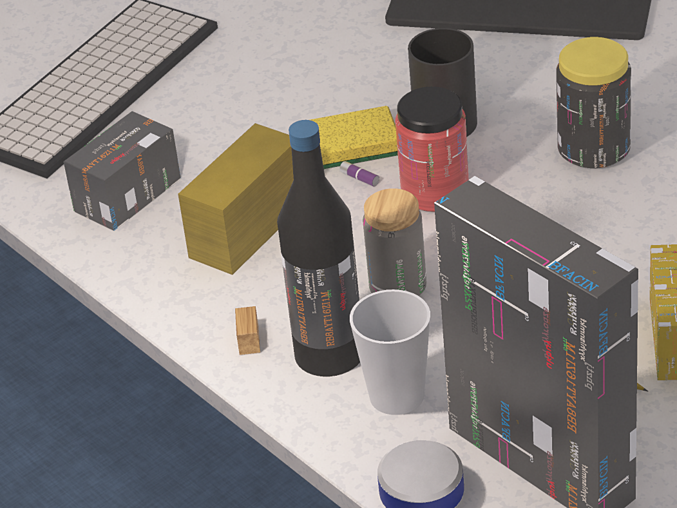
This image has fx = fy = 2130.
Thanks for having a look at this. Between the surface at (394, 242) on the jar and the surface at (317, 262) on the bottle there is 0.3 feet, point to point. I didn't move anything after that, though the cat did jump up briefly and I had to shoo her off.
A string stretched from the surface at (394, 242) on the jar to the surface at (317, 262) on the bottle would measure 0.3 feet.
